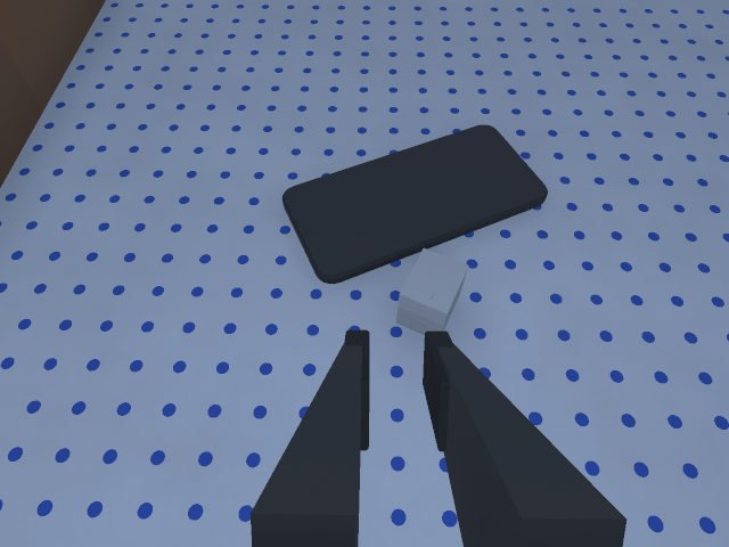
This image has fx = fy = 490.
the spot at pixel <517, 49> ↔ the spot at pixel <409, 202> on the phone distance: 7.9 inches.
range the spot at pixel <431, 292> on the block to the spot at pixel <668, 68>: 12.3 inches.
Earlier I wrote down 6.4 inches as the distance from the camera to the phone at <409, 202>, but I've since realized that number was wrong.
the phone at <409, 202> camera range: 12.2 inches.
